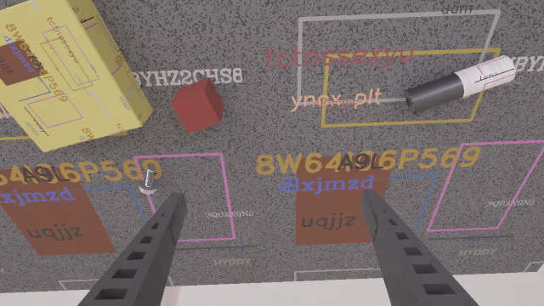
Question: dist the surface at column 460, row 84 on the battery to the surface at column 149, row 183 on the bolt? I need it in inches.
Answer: around 9.7 inches

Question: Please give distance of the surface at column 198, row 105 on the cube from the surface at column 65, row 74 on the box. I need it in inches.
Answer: around 3.2 inches

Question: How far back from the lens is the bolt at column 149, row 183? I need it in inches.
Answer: around 10.1 inches

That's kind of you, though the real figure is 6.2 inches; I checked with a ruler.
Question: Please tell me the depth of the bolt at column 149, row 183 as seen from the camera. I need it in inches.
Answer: 6.2 inches

